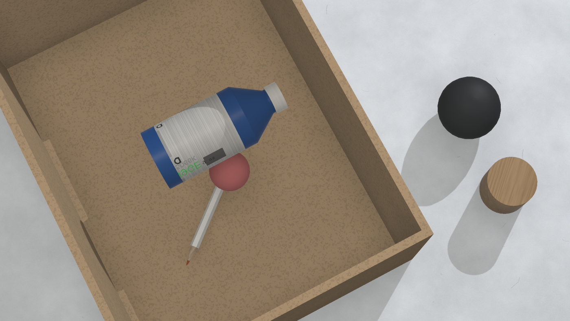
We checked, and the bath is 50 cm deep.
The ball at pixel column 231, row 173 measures 4.1 cm across.
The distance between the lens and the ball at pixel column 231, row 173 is 114.6 cm.
